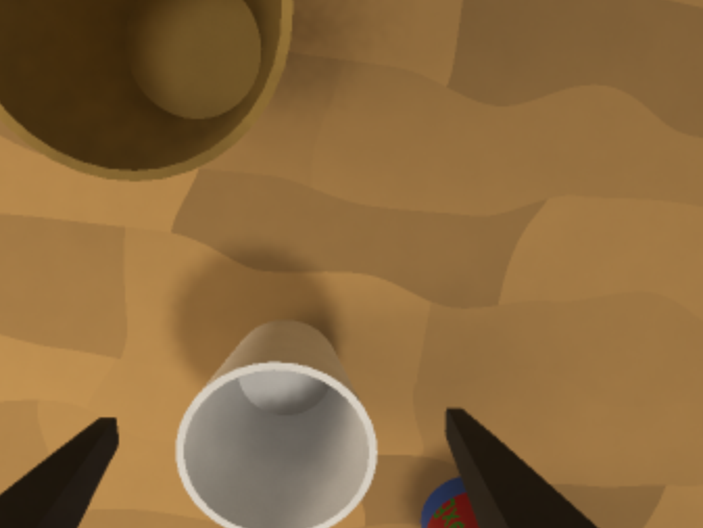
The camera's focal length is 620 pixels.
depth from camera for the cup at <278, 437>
295 millimetres.
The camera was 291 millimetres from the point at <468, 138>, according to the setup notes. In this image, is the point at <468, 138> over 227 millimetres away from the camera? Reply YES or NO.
YES.
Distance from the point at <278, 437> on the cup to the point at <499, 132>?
178 millimetres.
